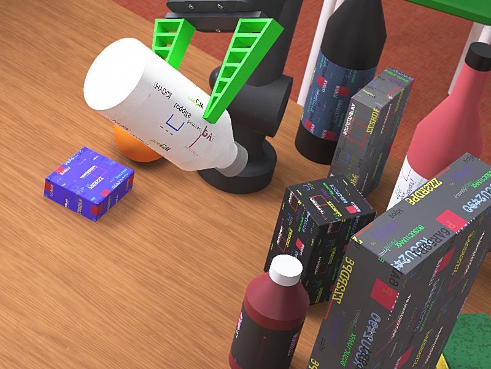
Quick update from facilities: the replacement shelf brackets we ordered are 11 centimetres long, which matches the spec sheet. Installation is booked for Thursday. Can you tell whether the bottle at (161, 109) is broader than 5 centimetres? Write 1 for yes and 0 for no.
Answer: 1
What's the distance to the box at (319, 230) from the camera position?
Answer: 110.2 centimetres
